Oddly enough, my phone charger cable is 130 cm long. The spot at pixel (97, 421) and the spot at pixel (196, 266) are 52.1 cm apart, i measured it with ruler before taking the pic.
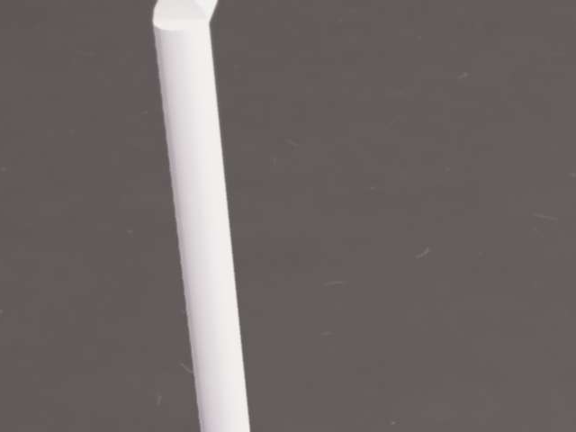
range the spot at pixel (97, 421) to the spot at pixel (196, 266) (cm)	52.1
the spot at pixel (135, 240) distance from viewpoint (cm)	120.3
